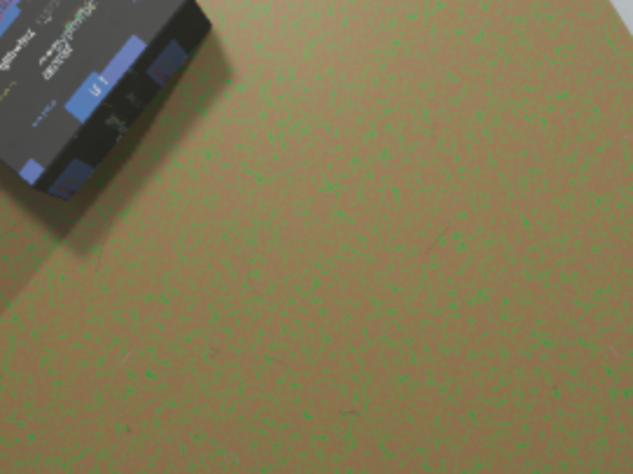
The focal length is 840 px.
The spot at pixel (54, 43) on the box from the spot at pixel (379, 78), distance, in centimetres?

11.2

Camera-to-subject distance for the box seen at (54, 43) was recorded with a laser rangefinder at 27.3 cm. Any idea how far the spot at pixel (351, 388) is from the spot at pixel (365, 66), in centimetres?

10.8

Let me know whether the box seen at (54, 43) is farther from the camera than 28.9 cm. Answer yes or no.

no

